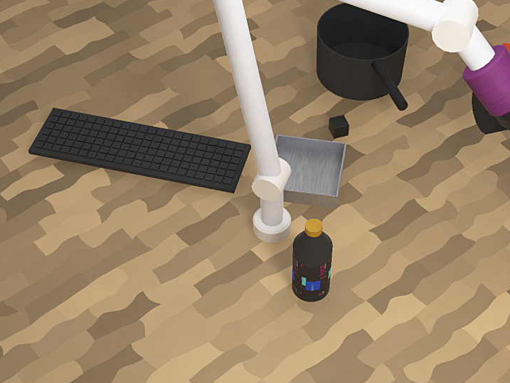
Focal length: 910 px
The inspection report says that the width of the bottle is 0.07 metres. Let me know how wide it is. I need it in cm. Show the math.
True span ≈ 7.0 cm (as stated)
Answer: 7.0 cm
